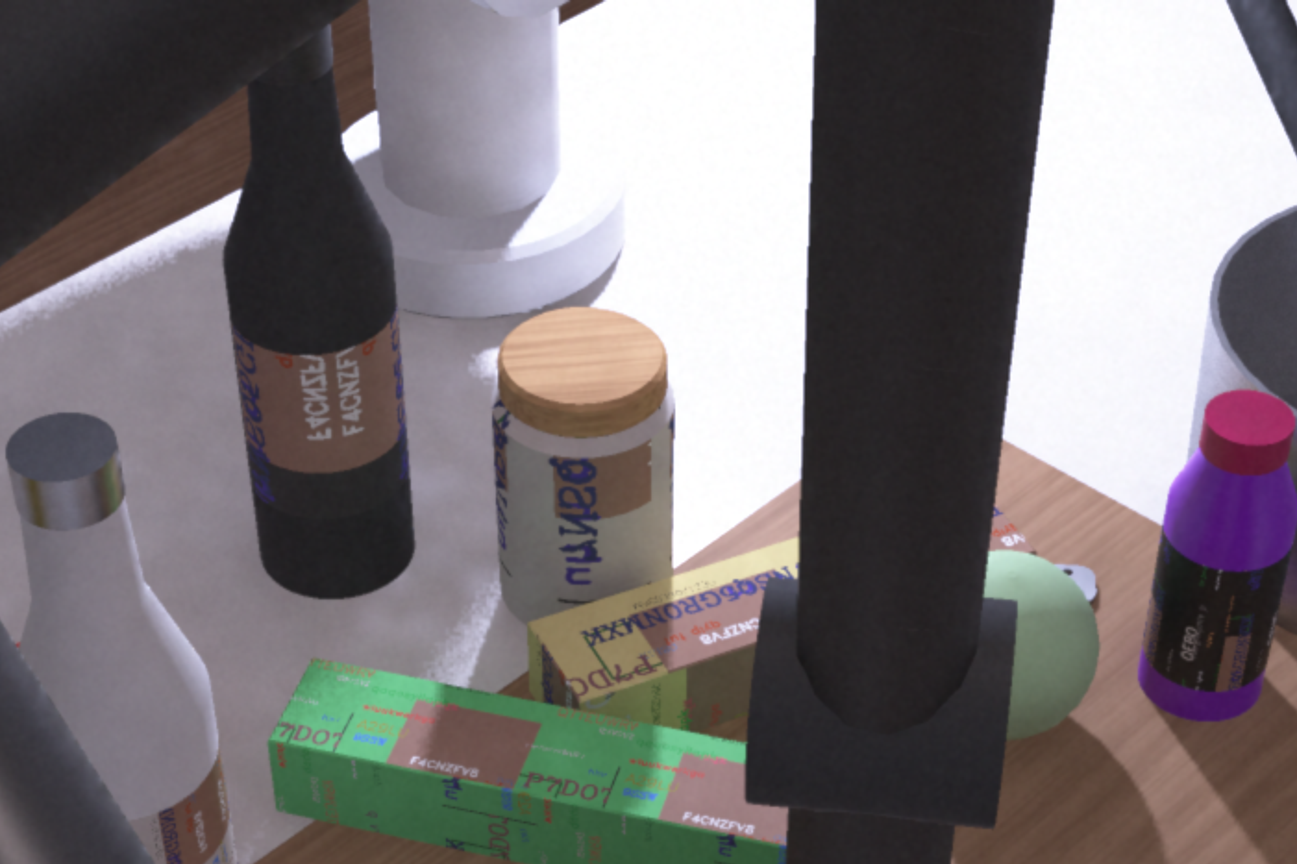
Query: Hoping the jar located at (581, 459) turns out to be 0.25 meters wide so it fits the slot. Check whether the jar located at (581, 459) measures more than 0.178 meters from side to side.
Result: no
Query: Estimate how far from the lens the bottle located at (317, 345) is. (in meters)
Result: about 0.972 meters
